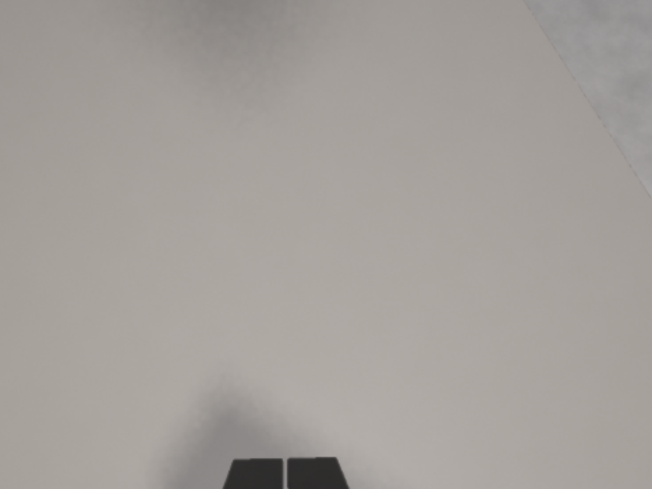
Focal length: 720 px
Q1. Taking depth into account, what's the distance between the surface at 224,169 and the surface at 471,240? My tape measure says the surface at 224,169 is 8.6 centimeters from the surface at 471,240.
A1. 8.6 centimeters.

